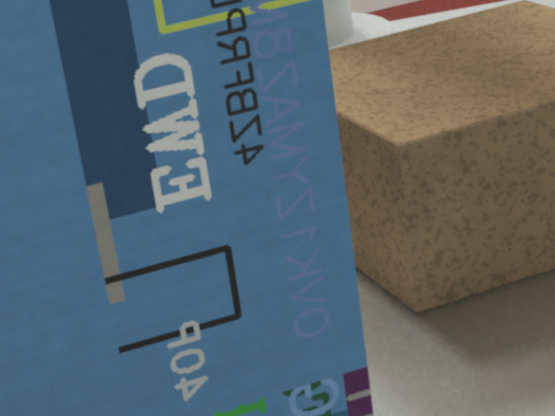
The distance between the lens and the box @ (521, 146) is 0.459 m.
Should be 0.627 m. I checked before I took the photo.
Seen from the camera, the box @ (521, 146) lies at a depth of 0.627 m.
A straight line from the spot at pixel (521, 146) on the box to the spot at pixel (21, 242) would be 0.321 m long.
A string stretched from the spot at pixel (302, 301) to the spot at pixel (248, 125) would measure 0.063 m.
